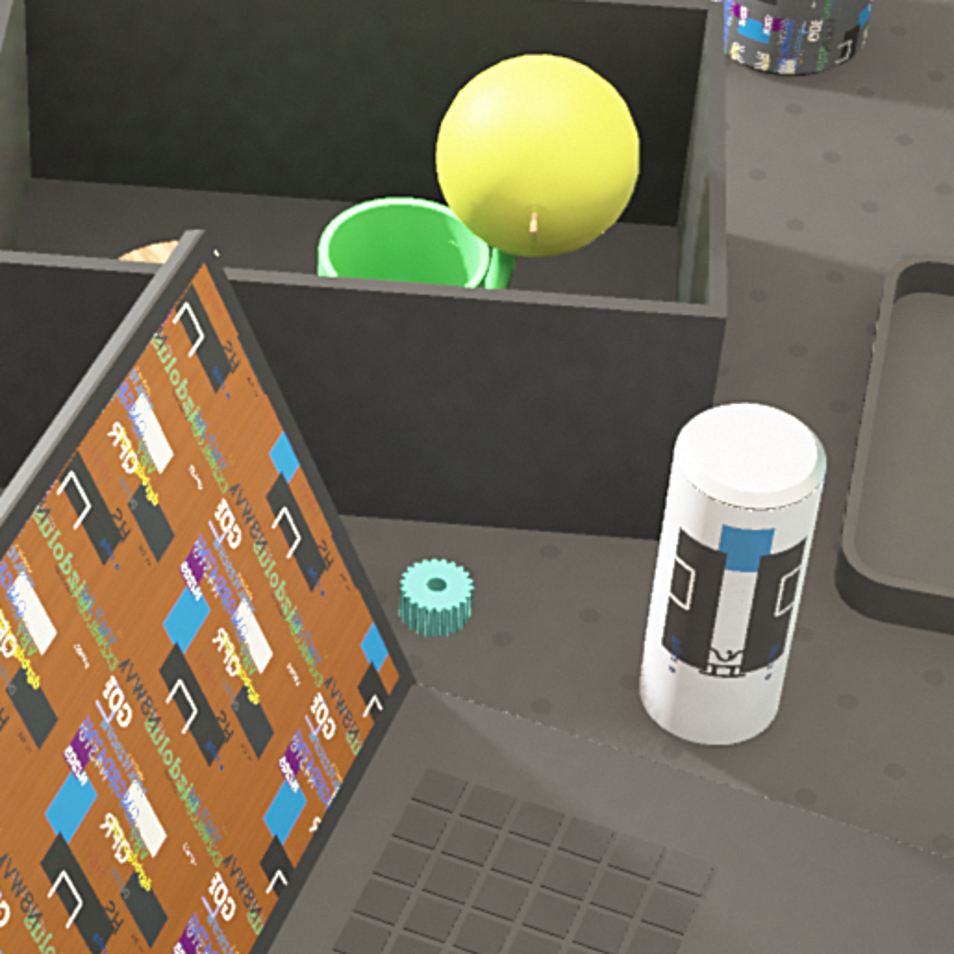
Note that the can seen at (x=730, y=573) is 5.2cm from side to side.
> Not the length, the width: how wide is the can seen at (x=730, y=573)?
5.2cm
